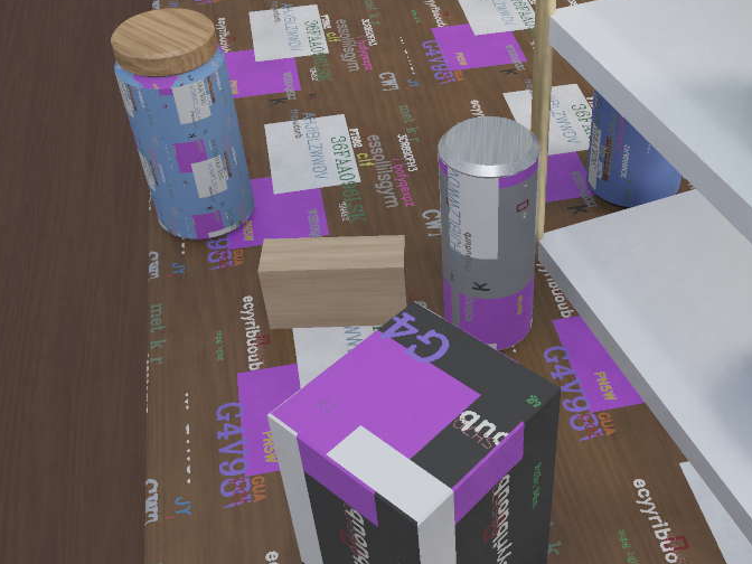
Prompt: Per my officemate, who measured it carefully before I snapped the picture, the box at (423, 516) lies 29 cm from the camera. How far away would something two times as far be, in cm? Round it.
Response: 58 cm

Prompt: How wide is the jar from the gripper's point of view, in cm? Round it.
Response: Around 7 cm

